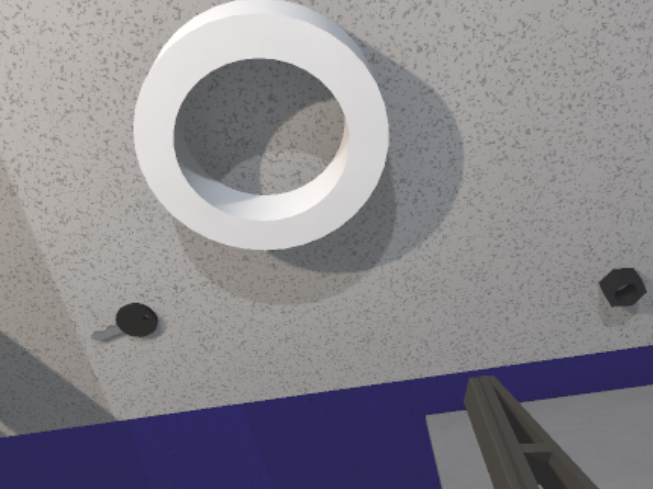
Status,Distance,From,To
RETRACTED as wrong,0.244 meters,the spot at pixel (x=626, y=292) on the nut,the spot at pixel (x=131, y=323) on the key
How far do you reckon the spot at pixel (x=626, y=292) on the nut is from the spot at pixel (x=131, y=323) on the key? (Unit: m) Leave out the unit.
0.281
